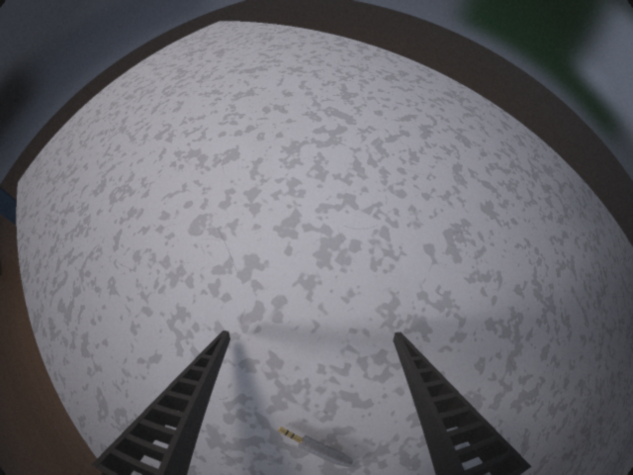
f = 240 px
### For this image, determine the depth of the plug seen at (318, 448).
About 92 mm.

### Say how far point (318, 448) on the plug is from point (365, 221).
About 138 mm.

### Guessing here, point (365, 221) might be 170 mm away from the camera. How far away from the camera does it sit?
About 155 mm.

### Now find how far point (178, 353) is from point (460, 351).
About 170 mm.

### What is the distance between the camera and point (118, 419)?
About 92 mm.

